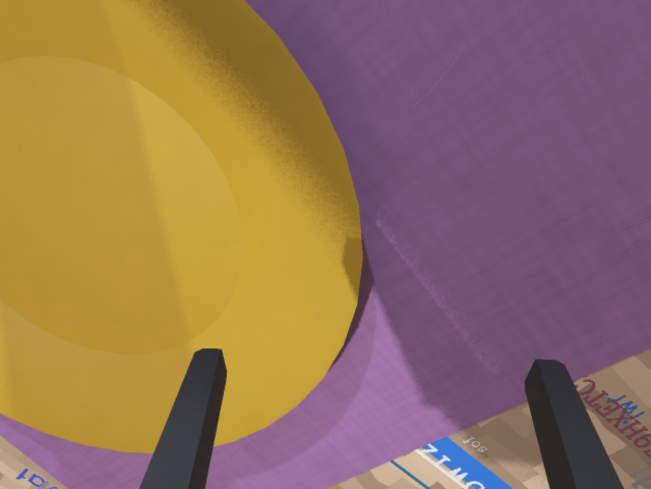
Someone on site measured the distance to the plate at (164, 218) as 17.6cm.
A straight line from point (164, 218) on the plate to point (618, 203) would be 14.4cm long.
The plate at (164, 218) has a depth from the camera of 17.6cm.
